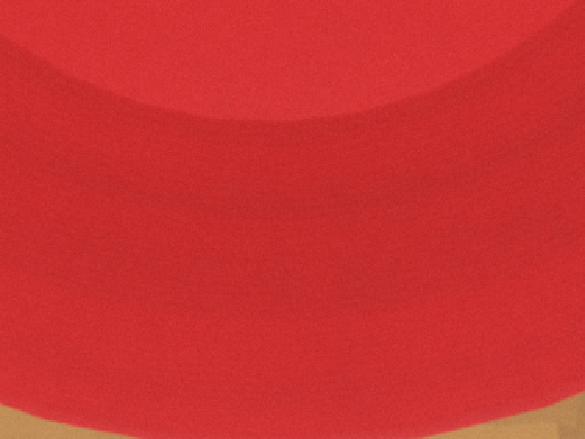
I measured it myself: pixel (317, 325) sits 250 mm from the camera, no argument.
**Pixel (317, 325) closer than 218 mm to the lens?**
no

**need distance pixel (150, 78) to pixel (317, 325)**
60 mm

